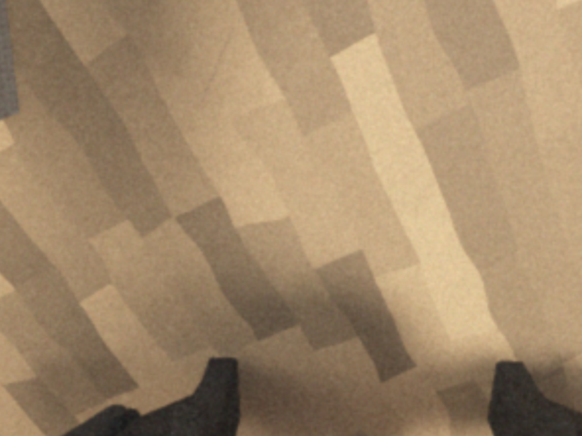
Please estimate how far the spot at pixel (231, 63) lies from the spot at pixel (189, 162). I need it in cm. About 2.1 centimetres.
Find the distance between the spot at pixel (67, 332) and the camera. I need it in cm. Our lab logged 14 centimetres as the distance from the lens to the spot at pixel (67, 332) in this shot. Depth: 14 centimetres.
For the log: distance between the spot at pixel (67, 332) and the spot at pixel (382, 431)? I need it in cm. 8.3 centimetres
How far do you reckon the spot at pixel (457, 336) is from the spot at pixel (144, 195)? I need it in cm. 7.9 centimetres
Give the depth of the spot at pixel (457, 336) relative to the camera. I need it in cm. It's 13.4 centimetres away.
